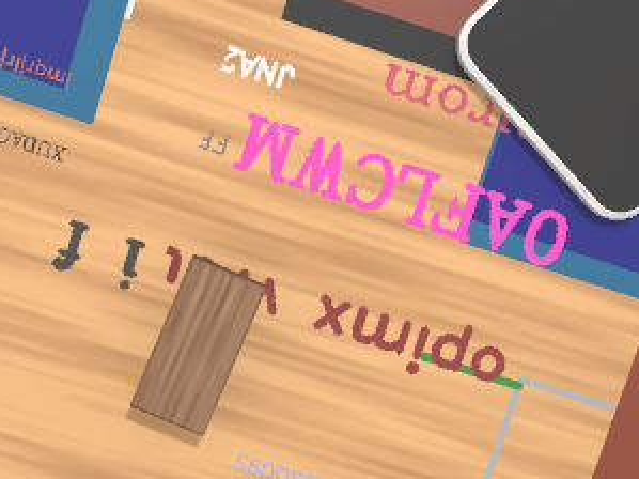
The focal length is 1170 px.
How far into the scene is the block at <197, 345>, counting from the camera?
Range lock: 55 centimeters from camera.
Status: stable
55 centimeters
